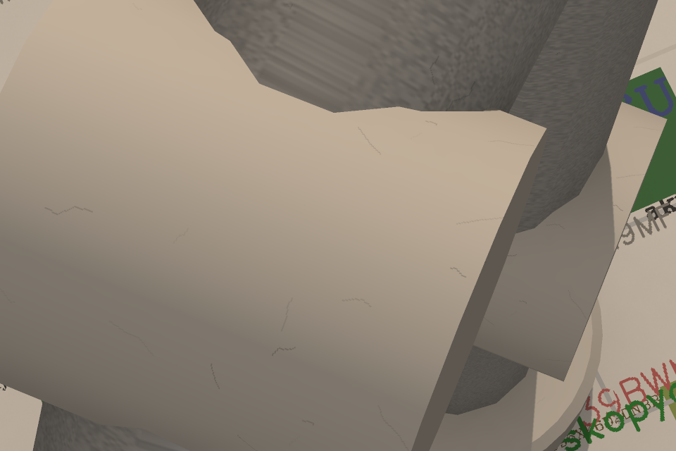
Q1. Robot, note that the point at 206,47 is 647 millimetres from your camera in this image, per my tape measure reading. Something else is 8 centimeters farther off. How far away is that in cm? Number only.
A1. 72.7

